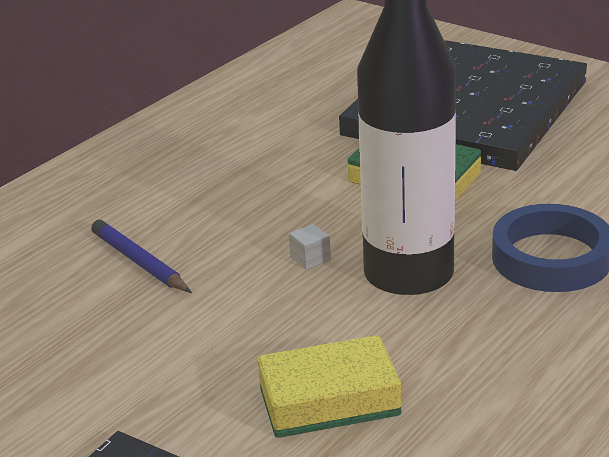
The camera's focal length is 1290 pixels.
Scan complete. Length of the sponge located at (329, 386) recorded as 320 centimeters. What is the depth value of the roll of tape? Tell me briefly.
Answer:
104.4 centimeters.
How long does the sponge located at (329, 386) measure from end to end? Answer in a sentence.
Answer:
That 320 centimeters doesn't fit this picture. I'd estimate 9.7 centimeters.
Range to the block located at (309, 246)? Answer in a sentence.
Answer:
Its depth is about 109.1 centimeters.
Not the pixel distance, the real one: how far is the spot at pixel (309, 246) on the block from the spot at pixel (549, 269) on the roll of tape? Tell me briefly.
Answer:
Somewhere around 19.9 centimeters.
